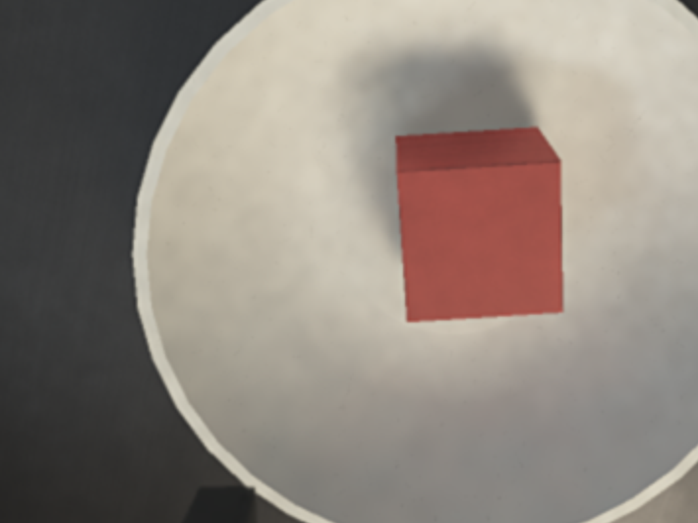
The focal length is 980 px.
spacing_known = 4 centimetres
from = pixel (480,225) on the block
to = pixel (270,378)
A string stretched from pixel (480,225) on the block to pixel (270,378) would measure 4 centimetres.
